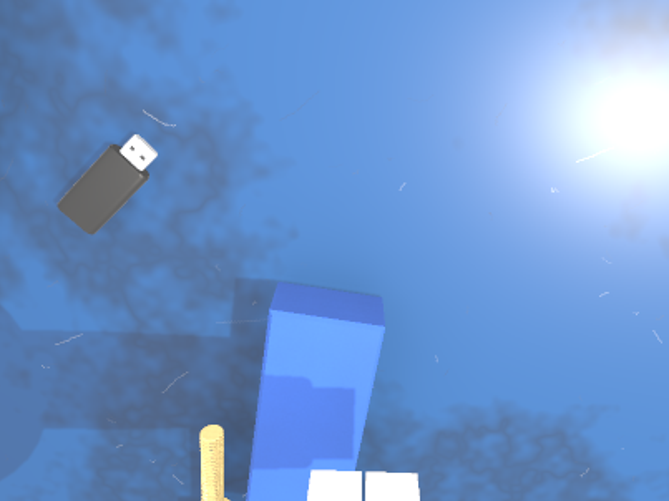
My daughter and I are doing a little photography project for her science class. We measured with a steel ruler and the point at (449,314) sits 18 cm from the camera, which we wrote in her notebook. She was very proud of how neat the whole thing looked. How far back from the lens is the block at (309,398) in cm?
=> 17 cm.
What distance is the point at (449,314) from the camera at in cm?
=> 18 cm.
